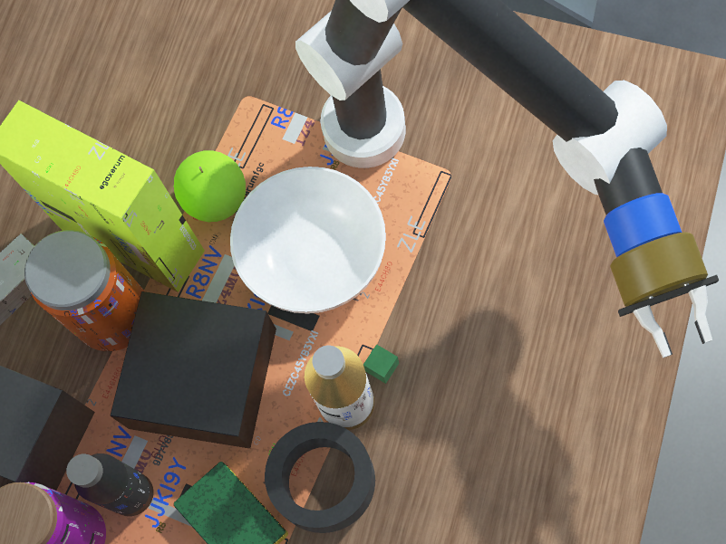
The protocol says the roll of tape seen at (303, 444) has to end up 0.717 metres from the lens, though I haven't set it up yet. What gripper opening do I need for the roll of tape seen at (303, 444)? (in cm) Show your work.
Depth ≈ 109.2 cm
Opposite edges: (281, 437), (360, 516)
Size in the image = √((360 − 281)² + (516 − 437)²) = 112 px
Focal length ≈ 1050 px
Physical size = depth × size in the image ÷ focal length = 109.2 × 112 ÷ 1050 = 11.6 cm
